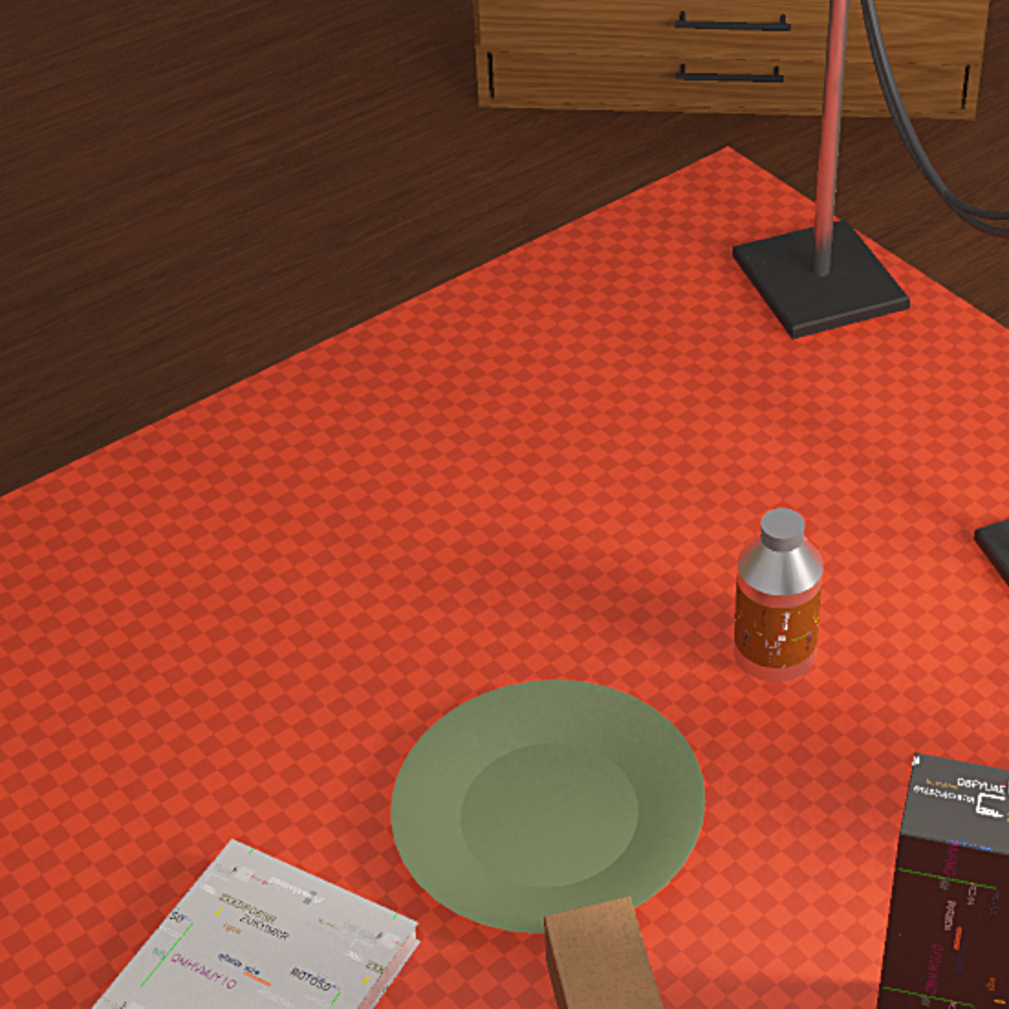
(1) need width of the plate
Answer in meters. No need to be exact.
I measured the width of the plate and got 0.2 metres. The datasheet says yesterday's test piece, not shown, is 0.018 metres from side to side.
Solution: The stated value is 0.2 metres.
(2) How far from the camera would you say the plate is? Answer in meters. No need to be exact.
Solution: The depth is 1.3 metres.
